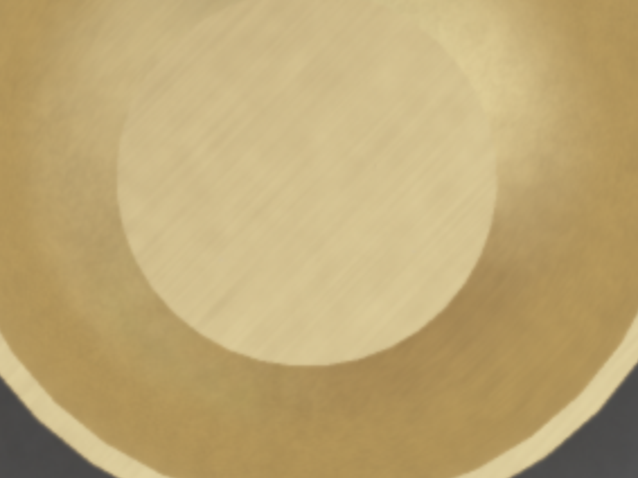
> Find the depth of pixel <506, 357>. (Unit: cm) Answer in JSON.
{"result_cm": 38.8}
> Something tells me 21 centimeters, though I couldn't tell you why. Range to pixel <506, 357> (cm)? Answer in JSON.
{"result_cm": 38.8}
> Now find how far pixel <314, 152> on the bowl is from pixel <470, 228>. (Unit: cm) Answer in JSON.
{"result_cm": 2.4}
